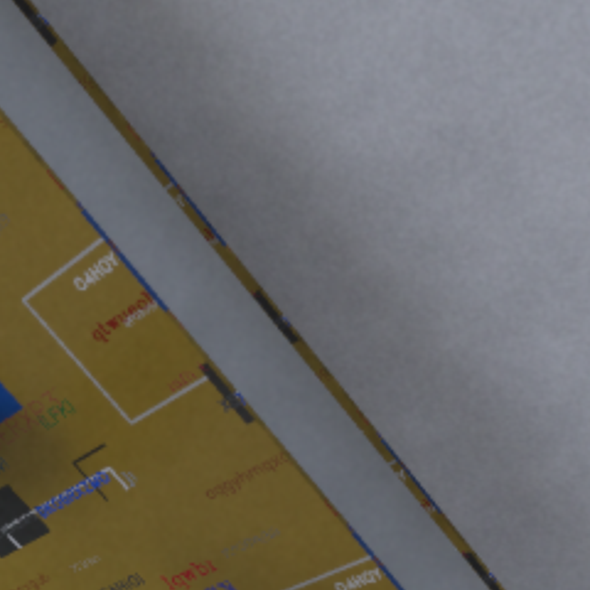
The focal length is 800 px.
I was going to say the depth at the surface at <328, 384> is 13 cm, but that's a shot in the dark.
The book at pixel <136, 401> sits 10 cm from the camera.
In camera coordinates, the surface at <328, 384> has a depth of 11 cm.
